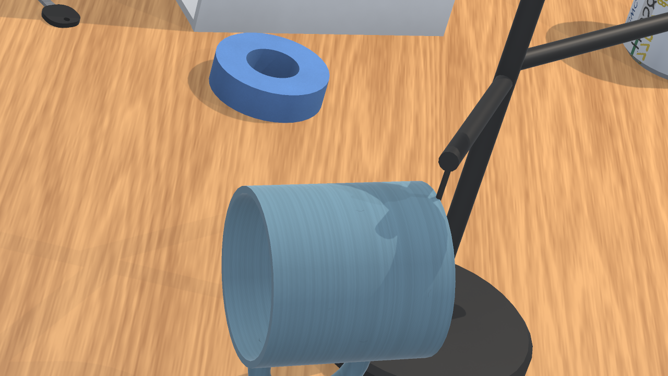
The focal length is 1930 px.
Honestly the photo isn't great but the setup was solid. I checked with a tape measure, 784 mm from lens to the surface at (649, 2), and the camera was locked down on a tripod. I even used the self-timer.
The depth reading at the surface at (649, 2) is 784 mm.
